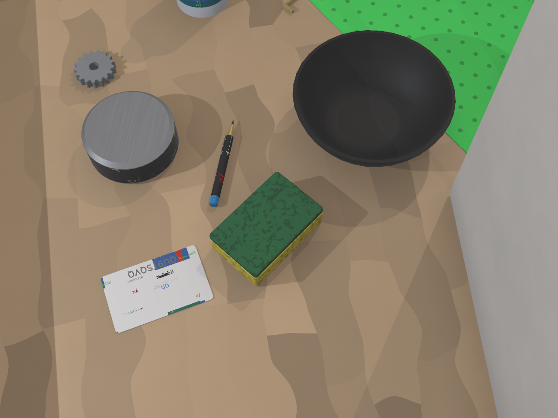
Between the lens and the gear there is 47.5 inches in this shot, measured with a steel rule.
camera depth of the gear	47.5 inches
